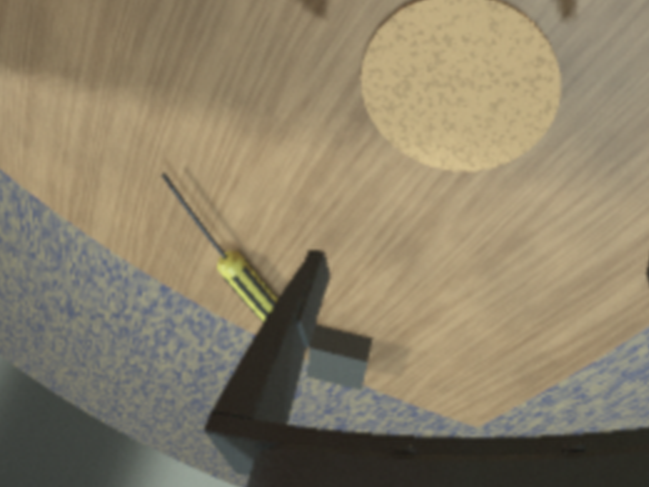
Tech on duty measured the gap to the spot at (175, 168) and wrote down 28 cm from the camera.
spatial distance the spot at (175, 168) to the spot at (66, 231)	174 cm
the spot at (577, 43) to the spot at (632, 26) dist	2 cm
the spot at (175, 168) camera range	28 cm
